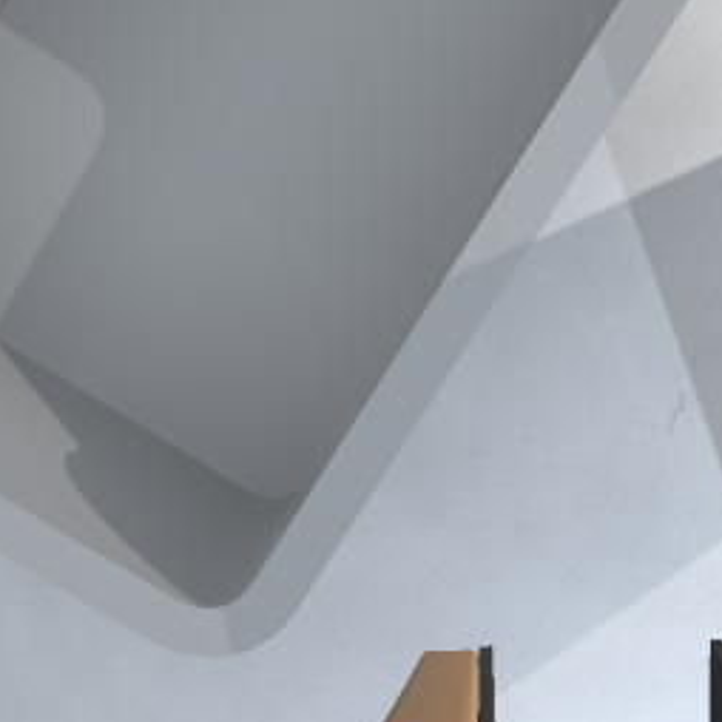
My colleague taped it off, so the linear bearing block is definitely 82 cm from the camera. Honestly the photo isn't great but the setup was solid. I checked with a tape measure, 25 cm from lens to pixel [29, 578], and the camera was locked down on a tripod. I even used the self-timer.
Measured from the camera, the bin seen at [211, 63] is 23 cm away.
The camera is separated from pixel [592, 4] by 22 cm.
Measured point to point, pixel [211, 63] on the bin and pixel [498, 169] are 5 cm apart.
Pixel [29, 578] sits 25 cm from the camera.
